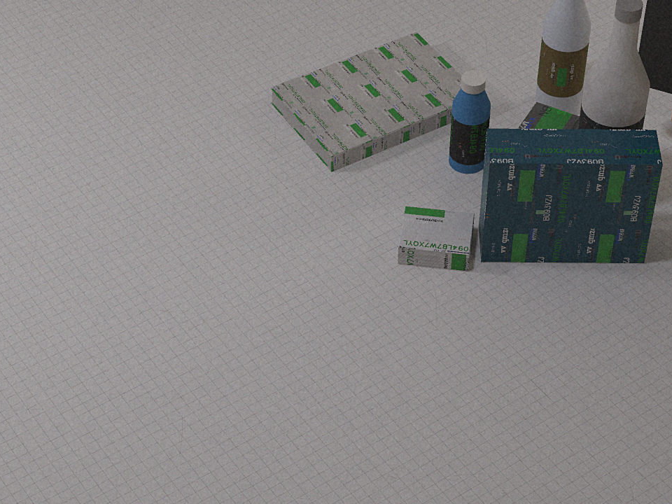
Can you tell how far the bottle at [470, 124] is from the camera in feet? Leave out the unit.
6.7
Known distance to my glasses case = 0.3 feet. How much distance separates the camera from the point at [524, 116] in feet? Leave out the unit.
7.2
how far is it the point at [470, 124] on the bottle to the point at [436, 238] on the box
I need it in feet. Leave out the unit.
0.5
